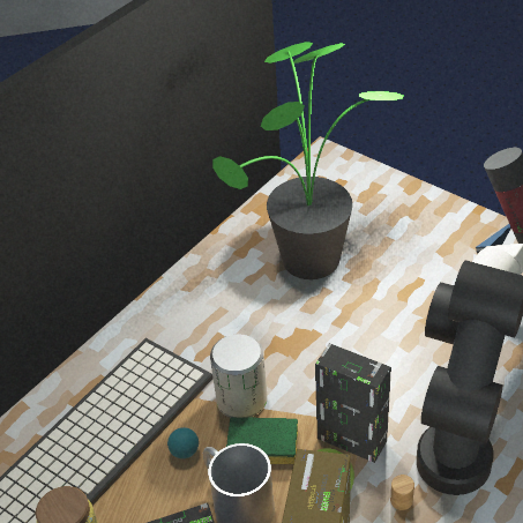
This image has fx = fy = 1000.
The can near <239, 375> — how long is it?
0.12 m
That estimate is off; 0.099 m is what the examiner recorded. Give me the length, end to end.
0.099 m
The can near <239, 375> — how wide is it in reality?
0.058 m
